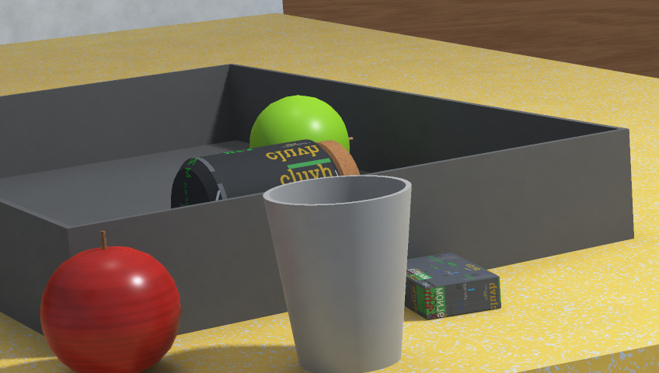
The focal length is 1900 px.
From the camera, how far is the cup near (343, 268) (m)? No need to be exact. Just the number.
1
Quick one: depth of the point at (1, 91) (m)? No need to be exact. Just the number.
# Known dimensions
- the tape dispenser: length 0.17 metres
2.31
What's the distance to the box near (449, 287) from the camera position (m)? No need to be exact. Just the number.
1.11
